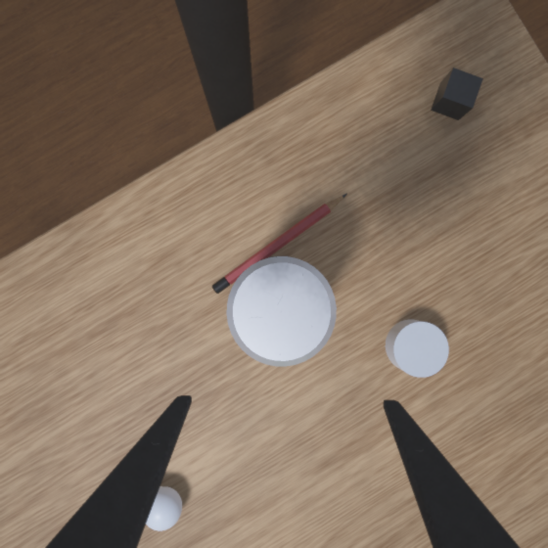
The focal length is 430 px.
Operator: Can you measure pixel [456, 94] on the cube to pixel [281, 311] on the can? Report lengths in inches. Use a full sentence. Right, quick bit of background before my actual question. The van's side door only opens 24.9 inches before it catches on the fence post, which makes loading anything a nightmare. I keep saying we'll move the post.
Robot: The Euclidean distance from pixel [456, 94] on the cube to pixel [281, 311] on the can measures 9.8 inches.
